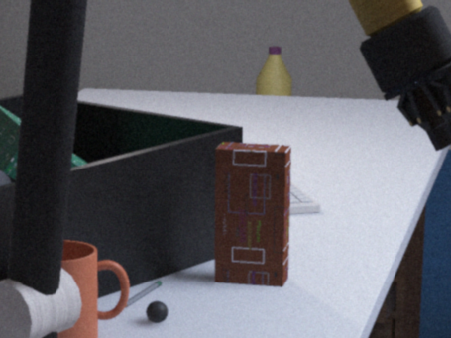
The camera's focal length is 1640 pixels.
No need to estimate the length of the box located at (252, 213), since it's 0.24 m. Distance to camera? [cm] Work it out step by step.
Actual span = 24.0 cm, as given
Endpoints: (250, 285), (253, 144)
Span in pixels = √((253 − 250)² + (285 − 144)²) = 141 px
Depth = focal length × actual span ÷ span in pixels = 1640 × 24.0 ÷ 141 = 279.1 cm
